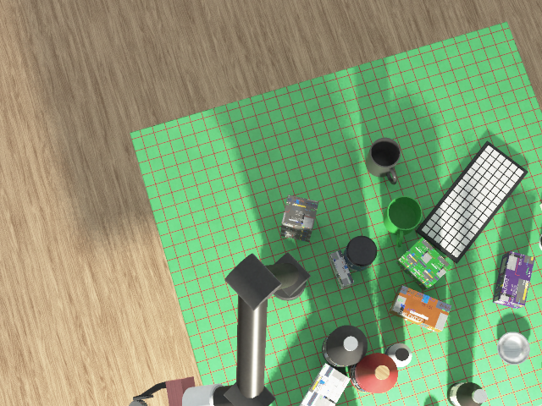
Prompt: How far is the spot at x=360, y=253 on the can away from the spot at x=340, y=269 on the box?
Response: 0.2 feet

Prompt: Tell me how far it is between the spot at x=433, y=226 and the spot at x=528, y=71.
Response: 3.5 feet

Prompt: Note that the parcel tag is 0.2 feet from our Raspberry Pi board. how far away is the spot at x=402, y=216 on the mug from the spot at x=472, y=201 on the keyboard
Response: 0.6 feet

